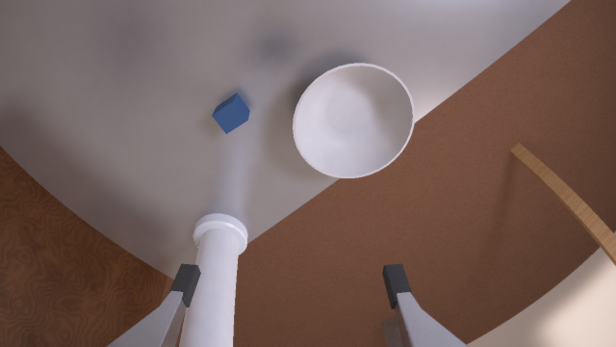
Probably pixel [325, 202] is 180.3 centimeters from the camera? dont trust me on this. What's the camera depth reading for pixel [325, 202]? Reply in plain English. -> Maybe 136 centimeters.
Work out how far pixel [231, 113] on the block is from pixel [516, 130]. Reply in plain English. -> Roughly 152.7 centimeters in a straight line.
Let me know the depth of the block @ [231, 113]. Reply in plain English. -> Maybe 31.2 centimeters.
